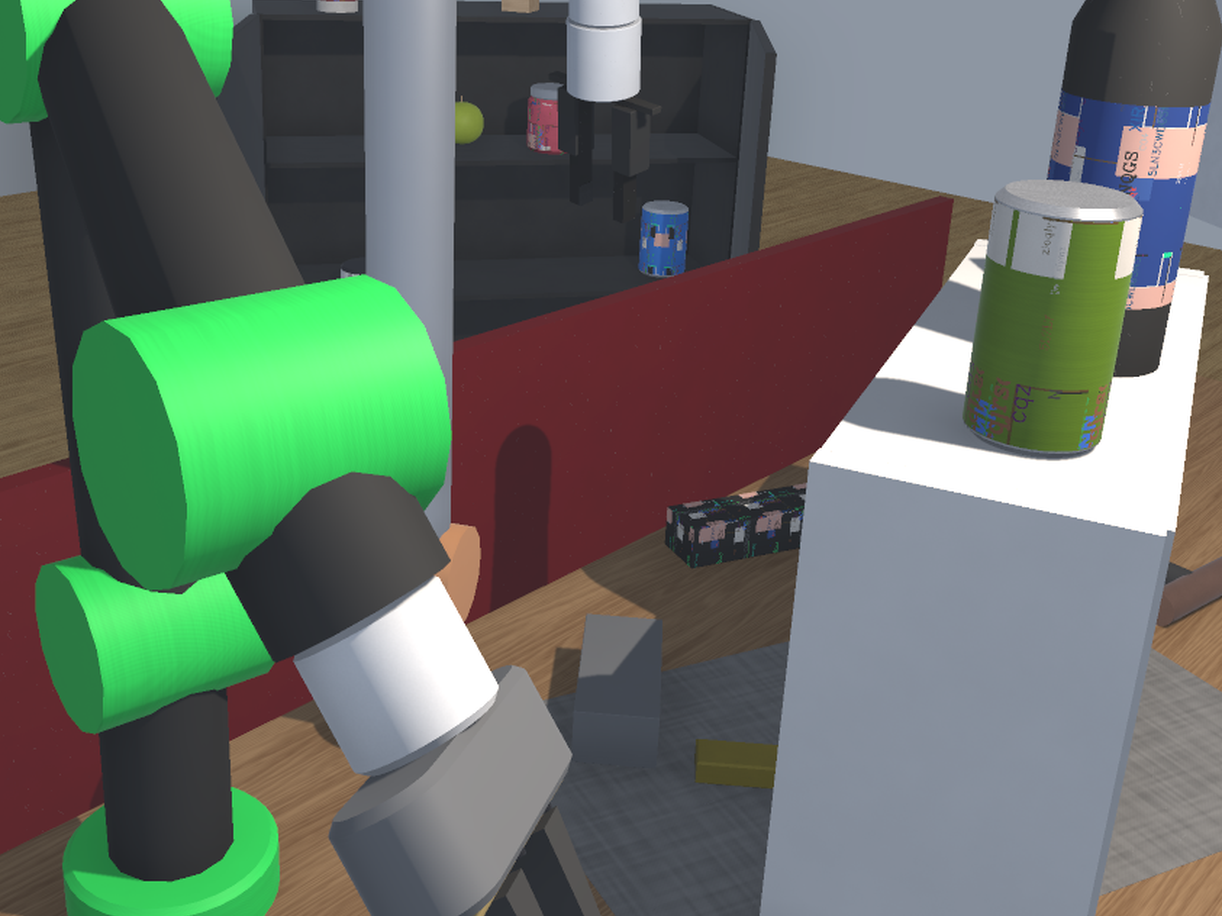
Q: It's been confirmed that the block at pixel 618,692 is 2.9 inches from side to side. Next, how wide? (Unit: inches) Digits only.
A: 2.9
